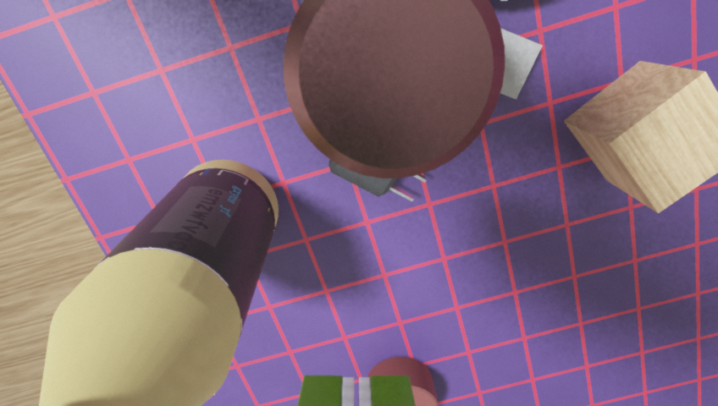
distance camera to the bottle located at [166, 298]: 138 mm
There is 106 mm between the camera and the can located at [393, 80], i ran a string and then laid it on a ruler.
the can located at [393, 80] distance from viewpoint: 106 mm
